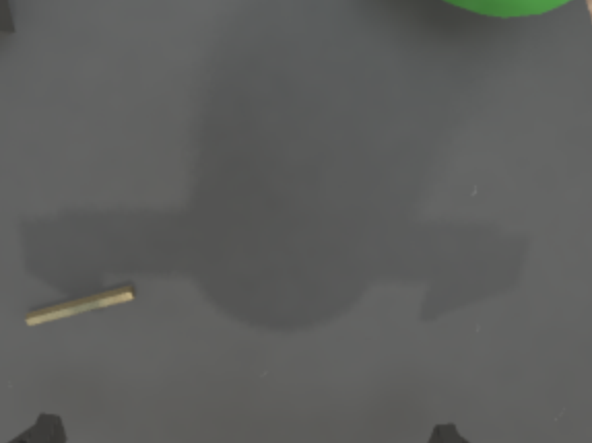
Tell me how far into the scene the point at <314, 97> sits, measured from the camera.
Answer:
12.6cm.
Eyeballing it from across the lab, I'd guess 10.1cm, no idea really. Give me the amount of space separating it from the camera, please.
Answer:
12.6cm.
